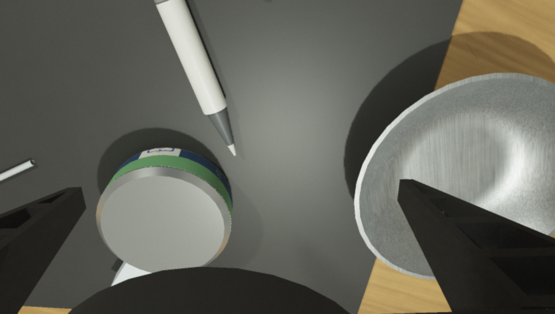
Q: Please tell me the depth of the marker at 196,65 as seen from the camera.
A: Approximately 8.8 in.
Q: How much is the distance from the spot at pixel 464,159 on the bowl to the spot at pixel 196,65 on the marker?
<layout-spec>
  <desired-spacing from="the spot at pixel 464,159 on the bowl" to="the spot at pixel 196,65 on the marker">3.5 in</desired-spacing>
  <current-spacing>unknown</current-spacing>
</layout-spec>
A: Straight line: 7.6 in.
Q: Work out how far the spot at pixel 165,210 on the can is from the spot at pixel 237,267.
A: My estimate is 3.8 in.
